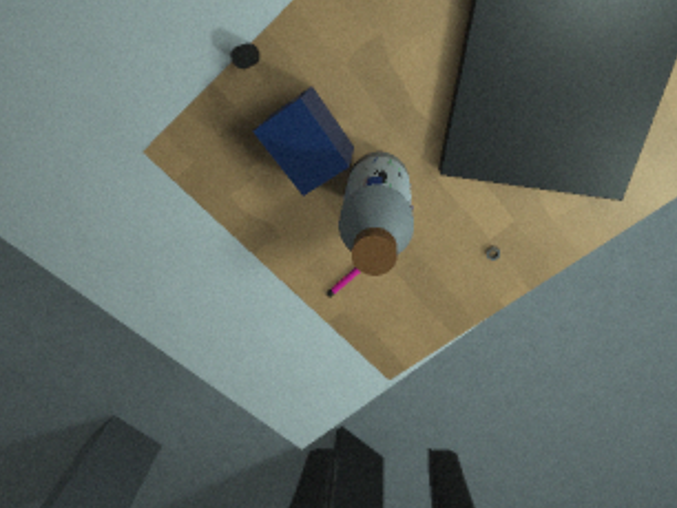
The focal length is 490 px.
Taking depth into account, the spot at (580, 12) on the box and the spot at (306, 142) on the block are 23.1 centimetres apart.
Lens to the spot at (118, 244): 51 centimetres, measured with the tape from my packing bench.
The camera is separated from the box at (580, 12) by 34.7 centimetres.
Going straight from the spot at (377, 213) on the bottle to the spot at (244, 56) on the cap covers 17.1 centimetres.
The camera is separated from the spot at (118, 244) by 51 centimetres.
